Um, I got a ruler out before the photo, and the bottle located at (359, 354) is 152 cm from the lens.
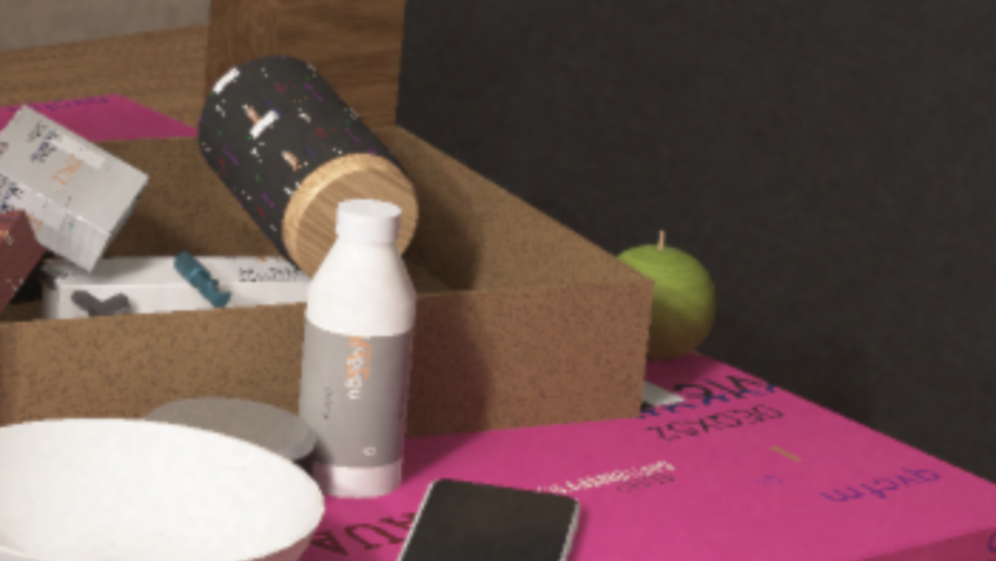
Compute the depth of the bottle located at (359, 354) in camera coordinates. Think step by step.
Distance: about 152.0 cm (given)
Answer: 152.0 cm
